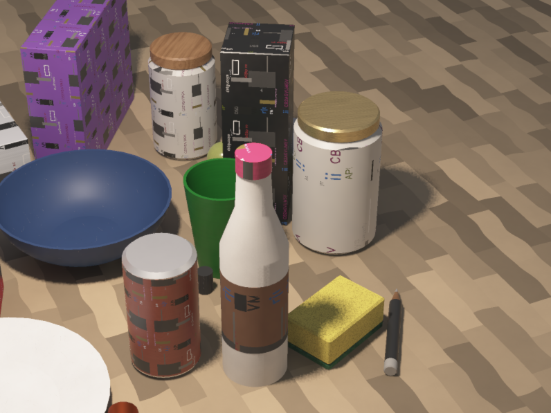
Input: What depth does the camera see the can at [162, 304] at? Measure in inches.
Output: 38.3 inches.
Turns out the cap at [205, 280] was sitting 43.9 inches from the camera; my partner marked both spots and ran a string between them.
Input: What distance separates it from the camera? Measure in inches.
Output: 43.9 inches.
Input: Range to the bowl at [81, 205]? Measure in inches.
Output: 48.9 inches.
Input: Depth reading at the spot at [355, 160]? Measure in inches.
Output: 43.8 inches.
